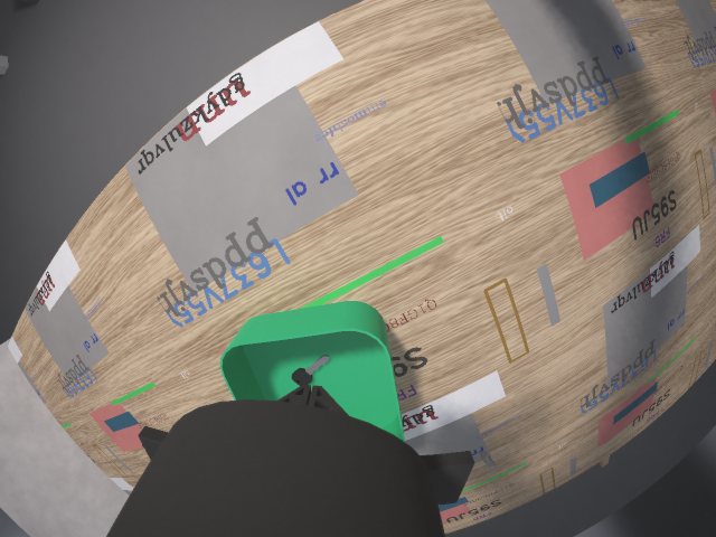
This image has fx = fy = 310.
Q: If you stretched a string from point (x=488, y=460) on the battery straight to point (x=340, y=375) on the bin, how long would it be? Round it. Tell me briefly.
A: I get 0.25 metres.
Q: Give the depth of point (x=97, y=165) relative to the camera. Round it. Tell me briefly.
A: 1.02 metres or so.
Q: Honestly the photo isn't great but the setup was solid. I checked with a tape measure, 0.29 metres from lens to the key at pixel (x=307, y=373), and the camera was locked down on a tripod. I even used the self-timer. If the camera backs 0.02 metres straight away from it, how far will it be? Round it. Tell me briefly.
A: That comes to 0.31 metres.
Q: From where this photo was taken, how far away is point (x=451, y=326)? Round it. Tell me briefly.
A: Depth: 0.28 metres.
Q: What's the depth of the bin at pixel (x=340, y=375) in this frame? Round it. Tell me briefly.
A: 0.29 metres.
